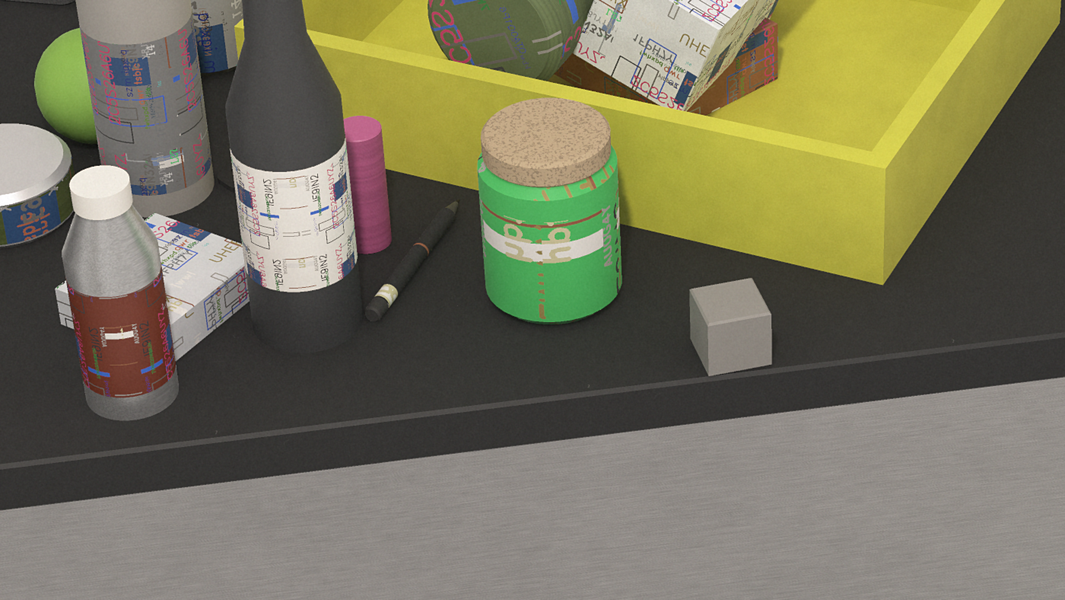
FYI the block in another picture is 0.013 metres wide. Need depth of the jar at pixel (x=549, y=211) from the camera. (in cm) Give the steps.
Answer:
Real size: about 12.0 cm
Opposite edges: (542, 98), (557, 323)
Size in the image = sqrt((557 - 542)^2 + (323 - 98)^2) = 225 px
Focal length: about 3050 px
Depth = focal length * real size / size in the image = 3050 * 12.0 / 225 = 162.7 cm
